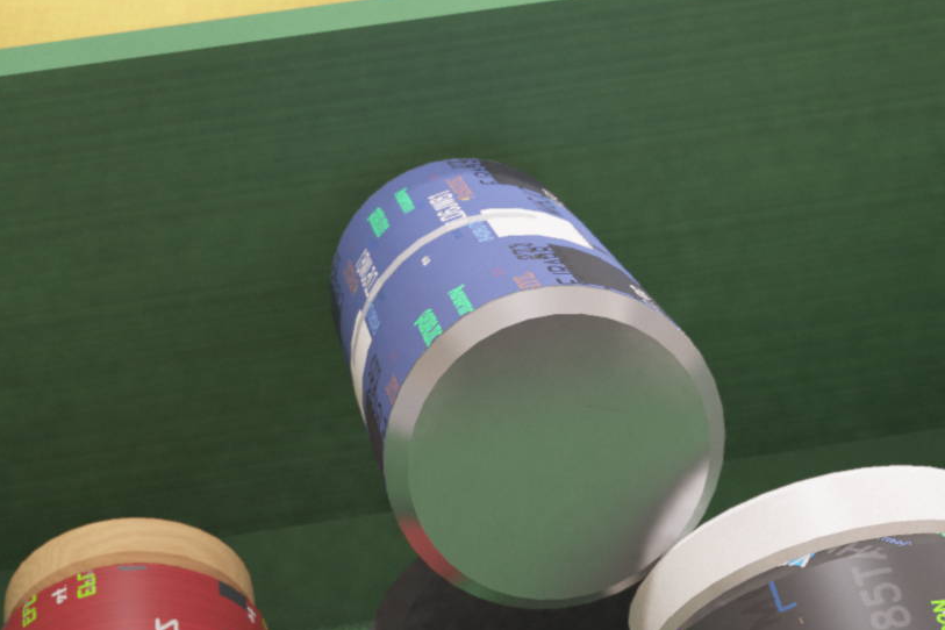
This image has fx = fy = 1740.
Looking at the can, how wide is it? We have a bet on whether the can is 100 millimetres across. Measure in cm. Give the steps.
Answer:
Depth ≈ 33.5 cm
Endpoints: (388, 498), (628, 274)
Size in the image = √((628 - 388)² + (498 - 274)²) = 328 px
Actual size = depth × size in the image / focal length = 33.5 × 328 / 1740 = 6.3 cm
